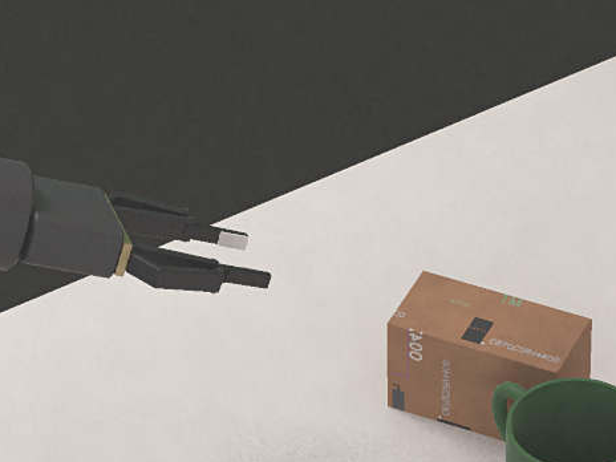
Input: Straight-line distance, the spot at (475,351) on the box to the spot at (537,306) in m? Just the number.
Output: 0.06
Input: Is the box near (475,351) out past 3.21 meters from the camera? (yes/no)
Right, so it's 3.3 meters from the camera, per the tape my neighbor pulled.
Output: Yes.
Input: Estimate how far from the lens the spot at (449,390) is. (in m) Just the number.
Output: 3.34
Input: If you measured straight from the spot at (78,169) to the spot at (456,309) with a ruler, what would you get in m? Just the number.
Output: 1.85
